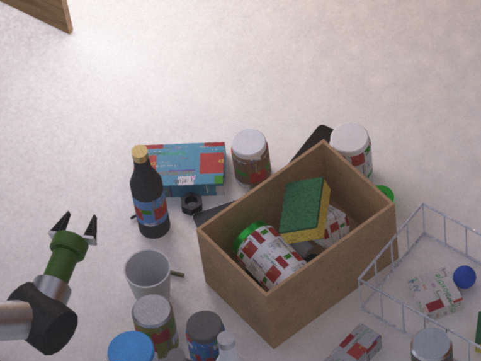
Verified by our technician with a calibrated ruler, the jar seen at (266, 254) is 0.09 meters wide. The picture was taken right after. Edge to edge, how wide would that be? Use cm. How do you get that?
Physical size = 9.0 cm, as given
There's nothing to calculate: the width is 9.0 cm.
